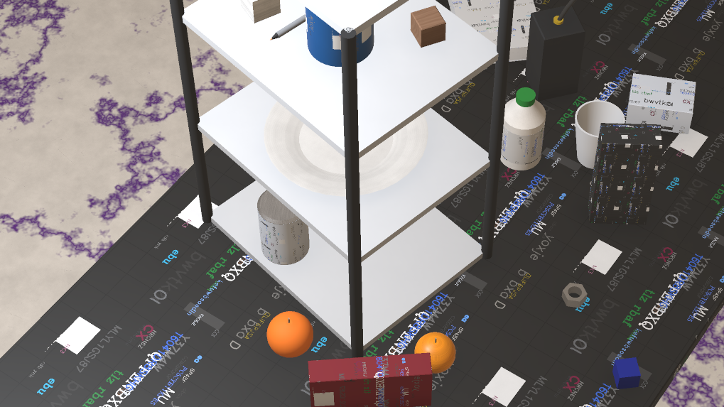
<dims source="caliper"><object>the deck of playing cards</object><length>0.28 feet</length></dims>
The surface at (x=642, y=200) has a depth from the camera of 8 feet.
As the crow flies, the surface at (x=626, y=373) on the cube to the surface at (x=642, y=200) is 1 foot.
